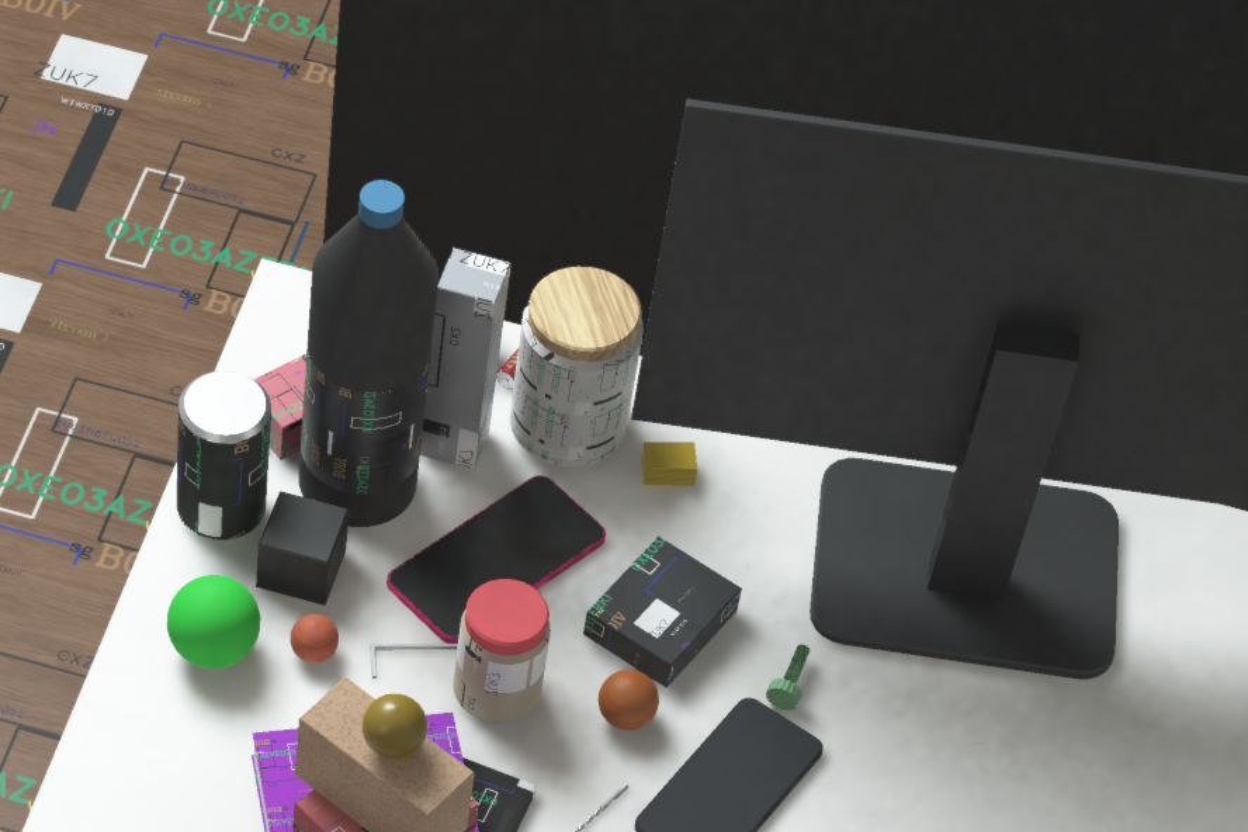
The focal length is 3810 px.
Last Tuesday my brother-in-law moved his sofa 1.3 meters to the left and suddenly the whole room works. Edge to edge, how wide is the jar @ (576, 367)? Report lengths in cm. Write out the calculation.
Depth ≈ 276.3 cm
Edges: (517, 357), (634, 376)
Apparent span = √((634 − 517)² + (376 − 357)²) = 119 px
Real span = depth × apparent span / focal length = 276.3 × 119 / 3810 = 8.6 cm
